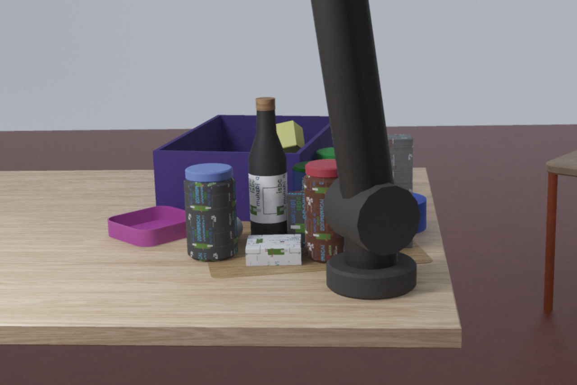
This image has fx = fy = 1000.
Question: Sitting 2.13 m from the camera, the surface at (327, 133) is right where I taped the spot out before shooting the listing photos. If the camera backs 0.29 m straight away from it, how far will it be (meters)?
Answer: That comes to 2.42 m.

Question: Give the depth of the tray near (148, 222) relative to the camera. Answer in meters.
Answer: It's 1.92 m away.

